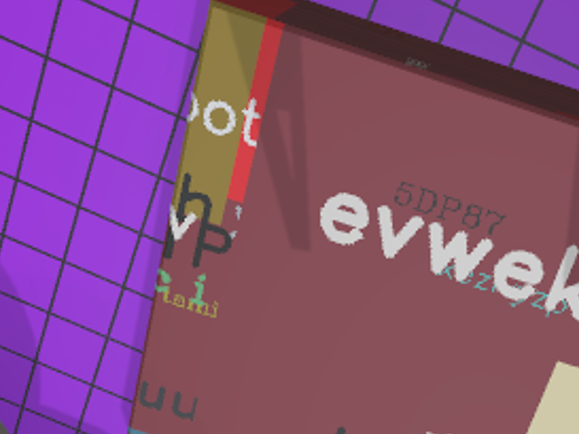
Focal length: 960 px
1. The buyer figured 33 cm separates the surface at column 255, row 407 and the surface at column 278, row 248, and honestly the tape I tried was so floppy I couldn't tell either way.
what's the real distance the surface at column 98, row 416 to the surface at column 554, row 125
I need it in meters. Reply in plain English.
It's about 0.121 meters.
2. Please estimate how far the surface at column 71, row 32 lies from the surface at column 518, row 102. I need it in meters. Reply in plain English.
I'd say 0.084 meters.
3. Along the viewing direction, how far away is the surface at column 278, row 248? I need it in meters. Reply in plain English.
0.161 meters from the camera.
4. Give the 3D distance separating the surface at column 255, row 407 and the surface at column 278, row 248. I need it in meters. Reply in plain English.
0.032 meters or so.
